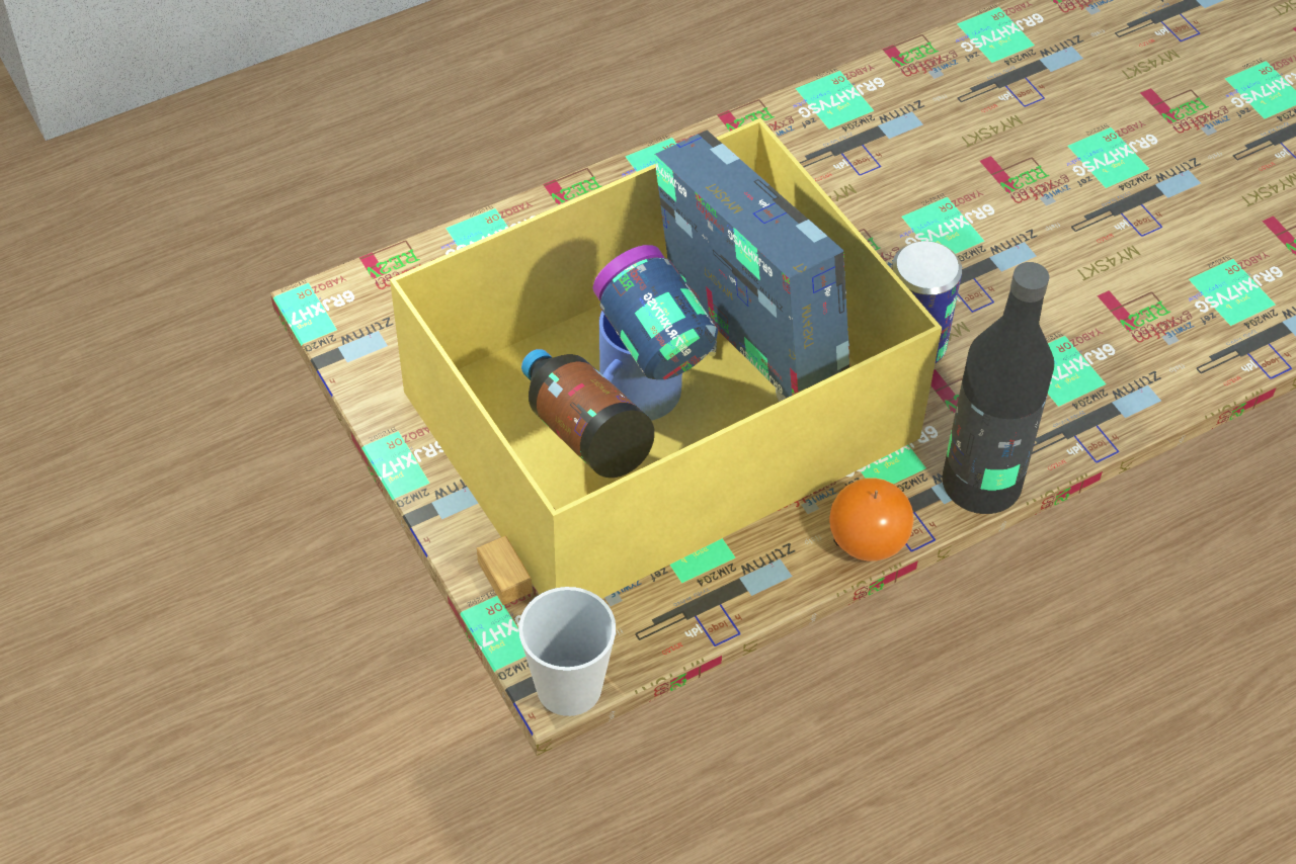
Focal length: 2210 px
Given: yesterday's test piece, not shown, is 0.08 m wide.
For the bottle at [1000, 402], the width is 0.07 m.
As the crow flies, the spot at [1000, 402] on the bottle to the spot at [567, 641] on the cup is 0.43 m.
